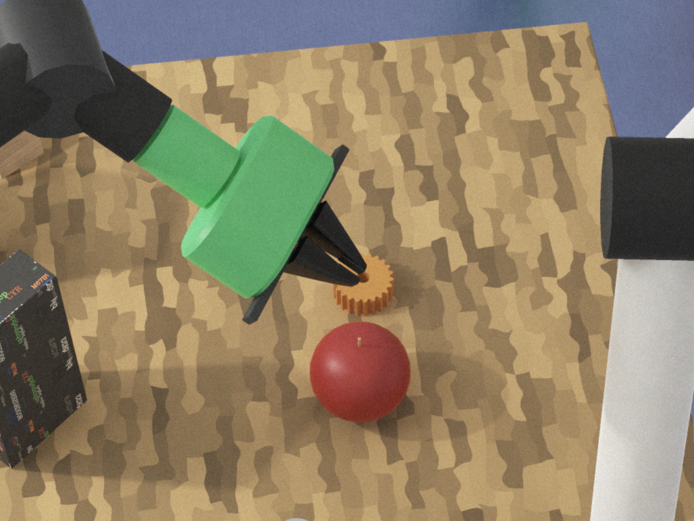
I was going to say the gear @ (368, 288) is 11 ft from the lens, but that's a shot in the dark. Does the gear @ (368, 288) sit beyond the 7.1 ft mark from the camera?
No
